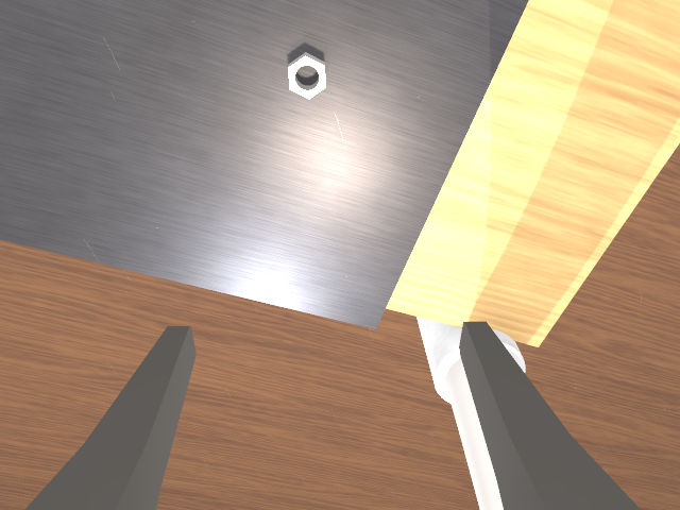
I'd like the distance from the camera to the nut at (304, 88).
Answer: 369 millimetres
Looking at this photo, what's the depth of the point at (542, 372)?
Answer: 1816 millimetres
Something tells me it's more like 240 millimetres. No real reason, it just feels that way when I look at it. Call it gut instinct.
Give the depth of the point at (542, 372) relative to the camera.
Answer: 1816 millimetres
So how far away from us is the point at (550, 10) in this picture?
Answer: 359 millimetres
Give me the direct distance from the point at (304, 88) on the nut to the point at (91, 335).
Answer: 1541 millimetres
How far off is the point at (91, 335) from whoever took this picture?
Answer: 1655 millimetres
